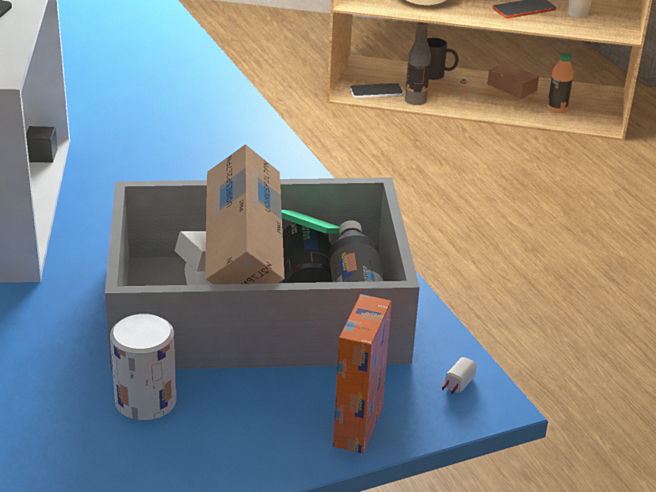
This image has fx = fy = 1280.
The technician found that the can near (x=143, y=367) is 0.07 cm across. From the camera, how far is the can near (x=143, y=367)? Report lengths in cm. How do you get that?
0.07 cm can't be right, so I'll go by the picture.
True size ≈ 7.2 cm
Endpoints: (113, 368), (174, 366)
Size in pixels = √((174 − 113)² + (368 − 366)²) = 61 px
Depth = focal length × true size ÷ size in pixels = 1280 × 7.2 ÷ 61 = 151.1 cm
